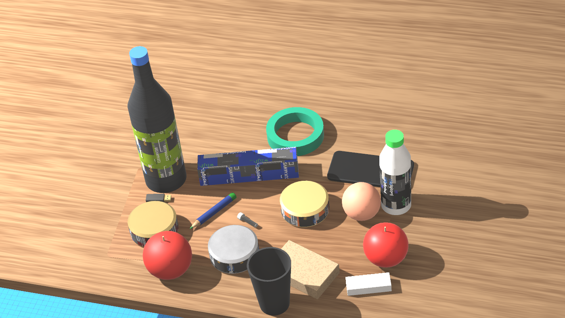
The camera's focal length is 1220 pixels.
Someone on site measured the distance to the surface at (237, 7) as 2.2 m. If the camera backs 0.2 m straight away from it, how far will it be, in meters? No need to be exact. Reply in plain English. That would be 2.4 m.
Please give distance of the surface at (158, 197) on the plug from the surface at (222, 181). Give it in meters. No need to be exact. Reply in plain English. It comes to 0.1 m.
